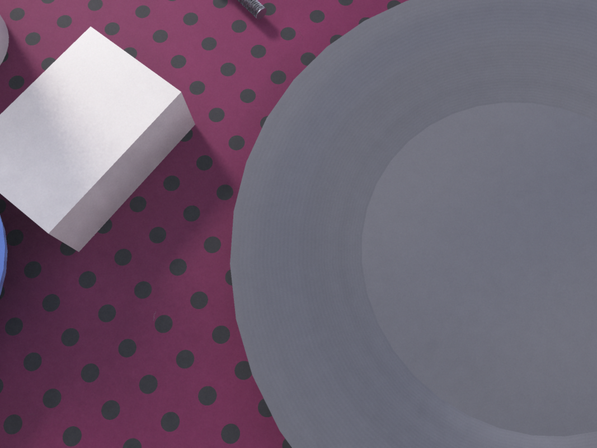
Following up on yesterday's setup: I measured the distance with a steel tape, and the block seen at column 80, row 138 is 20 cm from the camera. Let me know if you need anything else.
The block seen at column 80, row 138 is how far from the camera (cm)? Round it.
20 cm.
